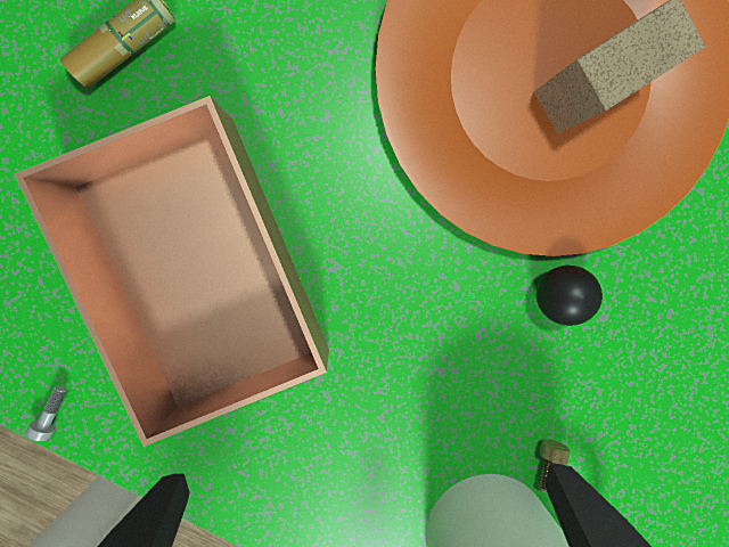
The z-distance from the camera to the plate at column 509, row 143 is 30.6 cm.
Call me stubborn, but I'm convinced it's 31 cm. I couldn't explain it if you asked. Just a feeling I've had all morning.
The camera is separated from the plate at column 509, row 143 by 30.6 cm.
